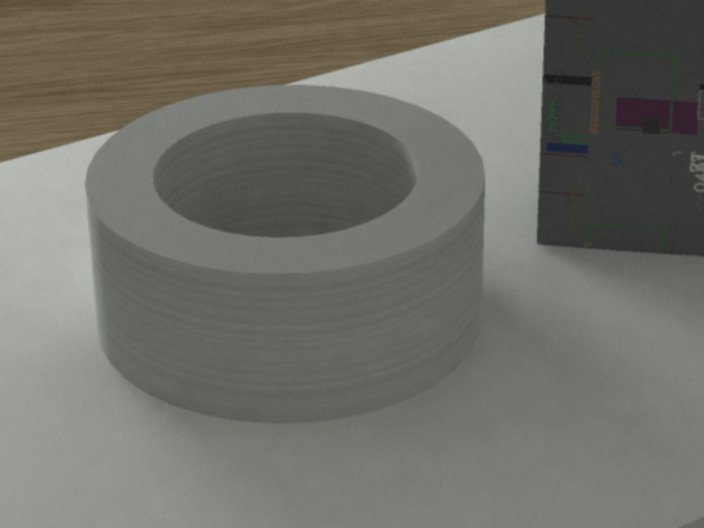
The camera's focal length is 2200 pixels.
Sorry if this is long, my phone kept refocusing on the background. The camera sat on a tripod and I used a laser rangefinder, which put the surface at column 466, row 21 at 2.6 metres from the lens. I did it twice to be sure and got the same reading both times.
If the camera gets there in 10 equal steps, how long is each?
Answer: 0.26 metres.
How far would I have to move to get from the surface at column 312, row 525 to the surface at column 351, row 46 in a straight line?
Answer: 2.13 metres.
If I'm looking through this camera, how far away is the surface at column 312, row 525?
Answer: 0.434 metres.
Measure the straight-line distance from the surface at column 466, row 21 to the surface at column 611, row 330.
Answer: 2.129 metres.
